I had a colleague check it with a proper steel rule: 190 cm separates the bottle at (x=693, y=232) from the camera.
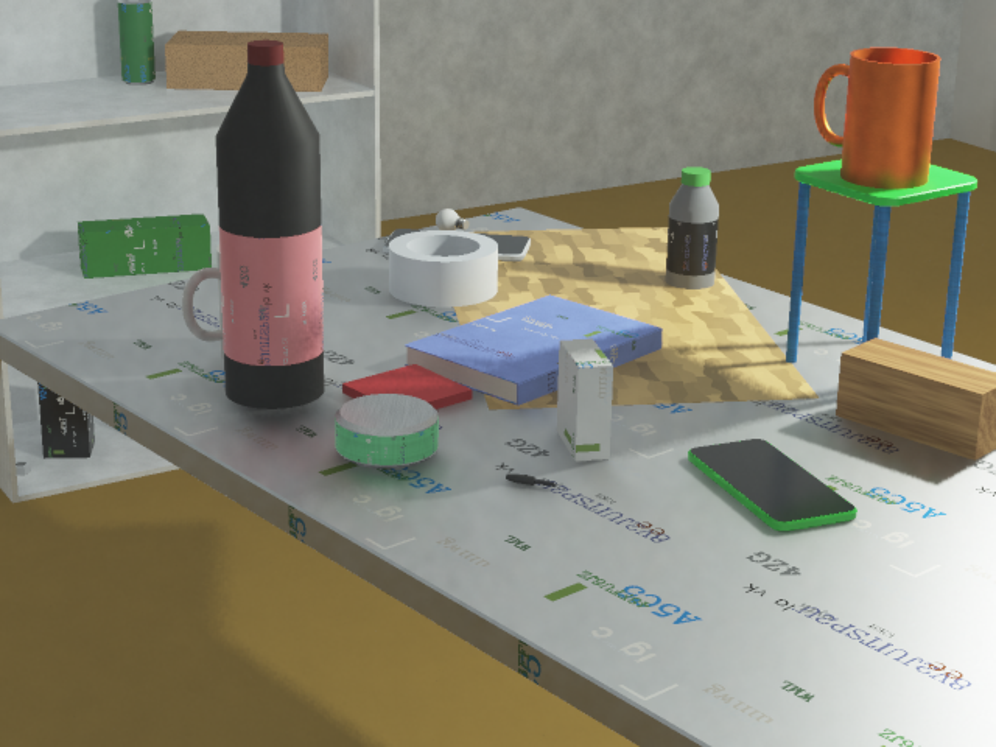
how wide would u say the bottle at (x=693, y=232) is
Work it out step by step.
Distance = 190.0 cm (given)
Edge pixels: (668, 226), (716, 229)
Size in pixels = sqrt((716 - 668)^2 + (229 - 226)^2) = 48 px
Focal length: about 1850 px
Real size = distance * size in pixels / focal length = 190.0 * 48 / 1850 = 4.9 cm
